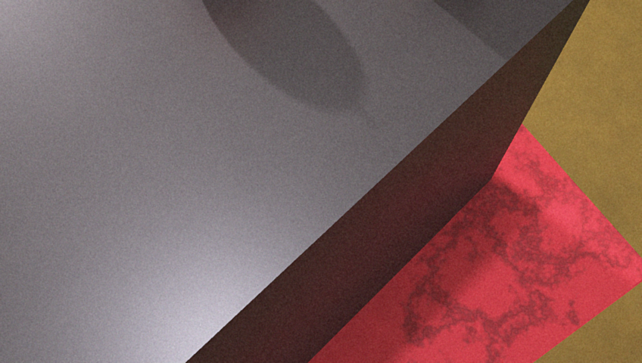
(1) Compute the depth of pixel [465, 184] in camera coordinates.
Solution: 28.1 inches
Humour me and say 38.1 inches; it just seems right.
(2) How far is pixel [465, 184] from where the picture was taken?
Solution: 28.1 inches
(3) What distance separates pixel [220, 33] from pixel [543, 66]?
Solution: 10.6 inches
